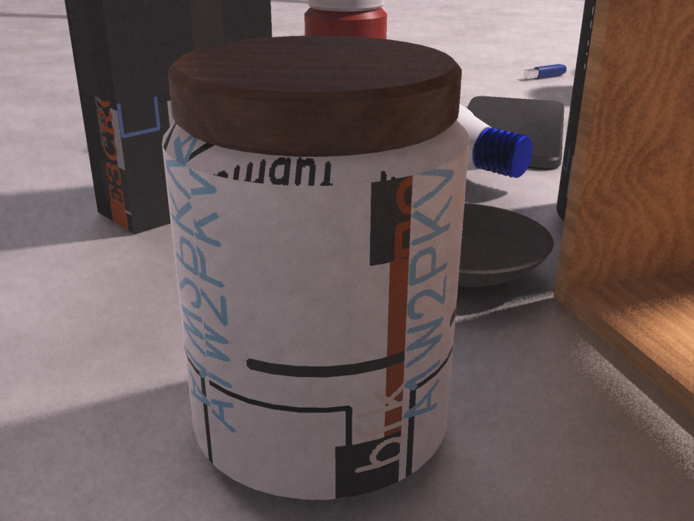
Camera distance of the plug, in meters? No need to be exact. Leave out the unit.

0.71

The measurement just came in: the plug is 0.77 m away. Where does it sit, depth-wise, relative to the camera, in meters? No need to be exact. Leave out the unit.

0.77

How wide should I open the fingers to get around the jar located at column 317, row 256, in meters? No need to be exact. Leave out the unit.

0.08

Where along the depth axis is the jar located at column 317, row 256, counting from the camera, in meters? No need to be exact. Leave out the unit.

0.19

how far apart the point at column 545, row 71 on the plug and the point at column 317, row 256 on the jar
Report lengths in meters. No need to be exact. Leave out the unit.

0.65

